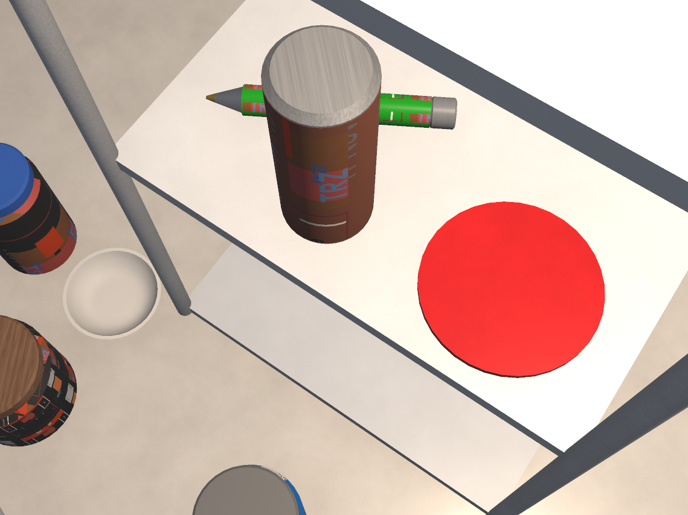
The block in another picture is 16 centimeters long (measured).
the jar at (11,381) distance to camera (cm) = 65
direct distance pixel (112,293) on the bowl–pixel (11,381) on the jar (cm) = 14
